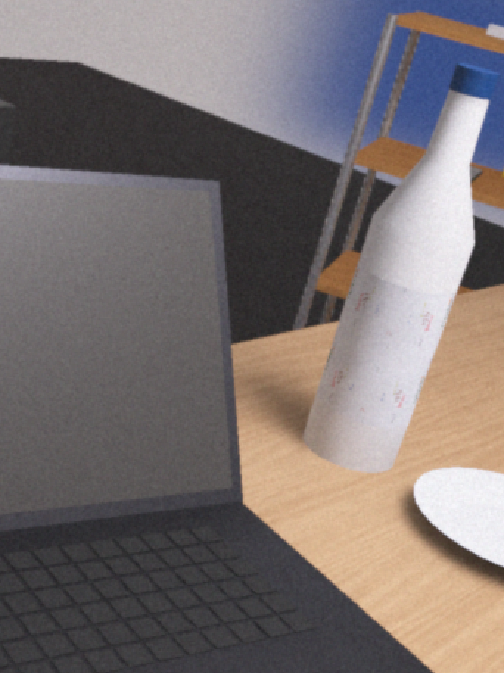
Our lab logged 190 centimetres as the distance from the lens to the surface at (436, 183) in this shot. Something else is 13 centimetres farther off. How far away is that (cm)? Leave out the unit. 203
